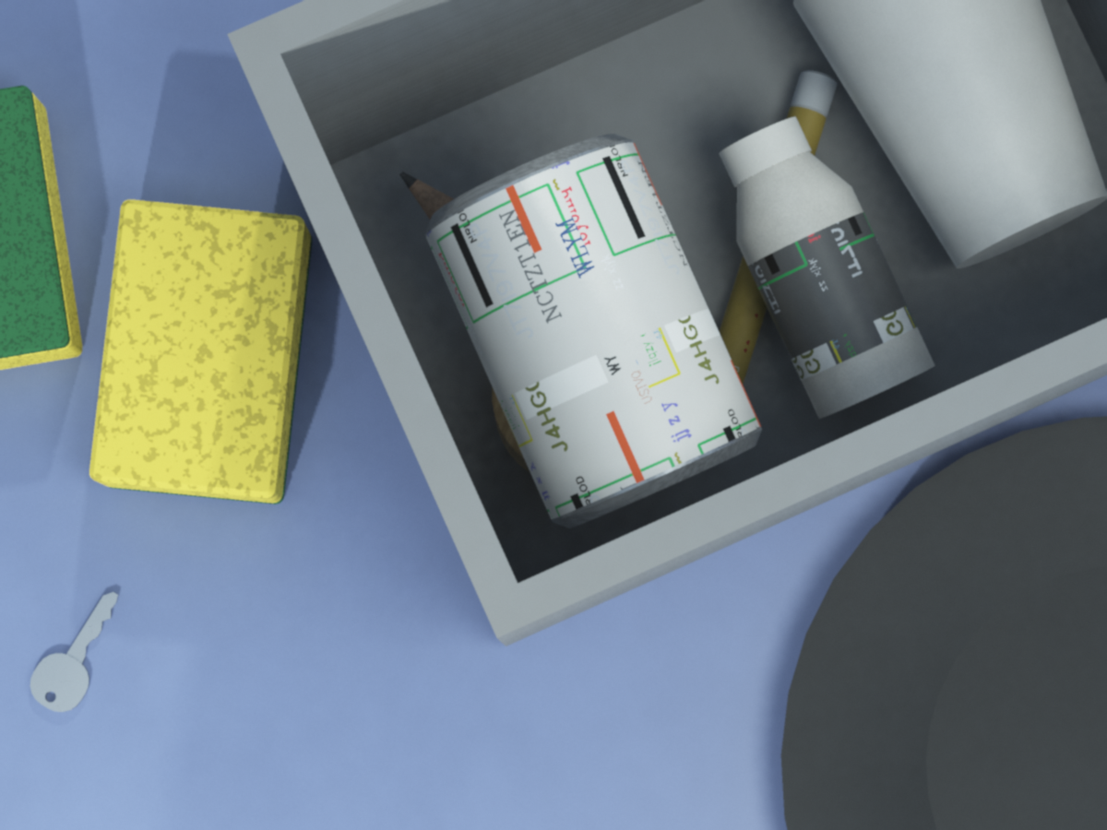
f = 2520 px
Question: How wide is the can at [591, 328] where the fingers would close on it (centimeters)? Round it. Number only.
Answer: 7

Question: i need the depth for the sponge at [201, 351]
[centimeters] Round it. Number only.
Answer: 89

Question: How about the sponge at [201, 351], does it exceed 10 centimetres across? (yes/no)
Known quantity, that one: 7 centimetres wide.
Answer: No

